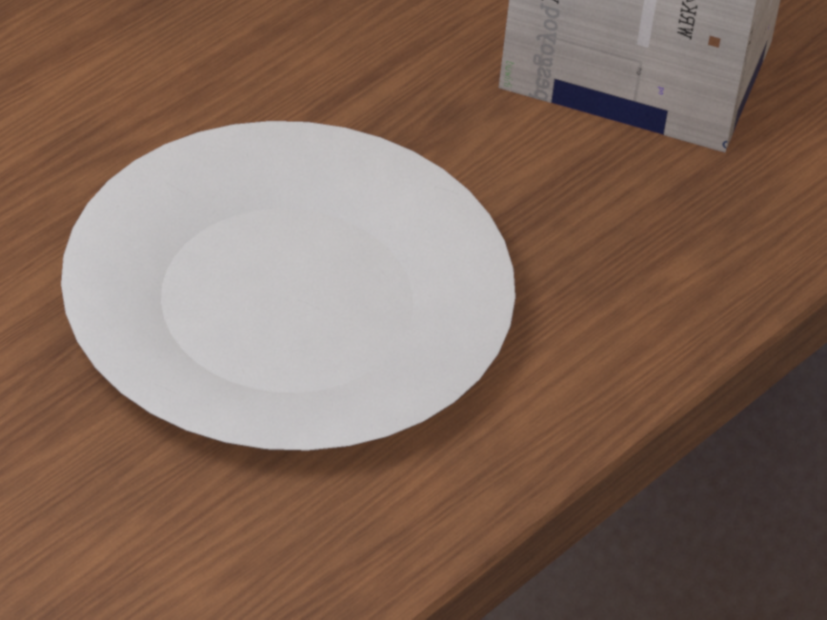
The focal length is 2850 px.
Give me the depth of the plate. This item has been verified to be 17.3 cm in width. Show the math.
Actual span = 17.3 cm (given)
Edge pixels: (62, 285), (514, 285)
Apparent span = 514 − 62 = 452 px
Distance from the camera = focal length × actual span / apparent span = 2850 × 17.3 / 452 = 109.1 cm
